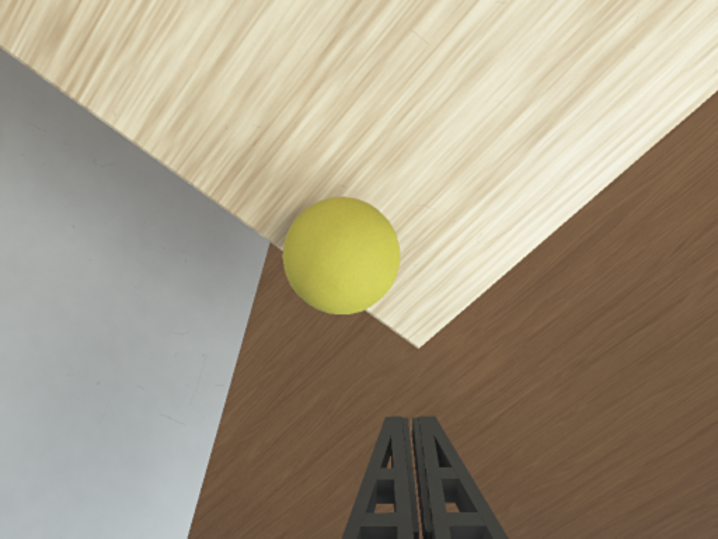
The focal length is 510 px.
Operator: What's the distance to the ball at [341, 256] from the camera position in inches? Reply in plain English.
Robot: Roughly 7.4 inches.
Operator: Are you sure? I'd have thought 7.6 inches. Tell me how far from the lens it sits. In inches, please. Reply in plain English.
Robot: Estimated at 7.4 inches.
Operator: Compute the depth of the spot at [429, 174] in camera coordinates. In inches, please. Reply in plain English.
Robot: It's roughly 8.7 inches from the lens.
